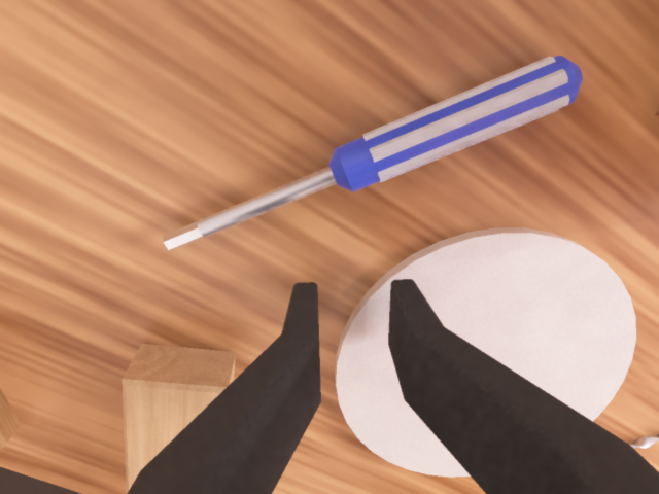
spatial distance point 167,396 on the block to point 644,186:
14.4 cm.
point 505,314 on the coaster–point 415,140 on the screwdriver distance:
6.4 cm.
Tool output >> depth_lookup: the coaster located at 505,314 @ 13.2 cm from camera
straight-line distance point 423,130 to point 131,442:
12 cm.
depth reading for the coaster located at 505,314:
13.2 cm.
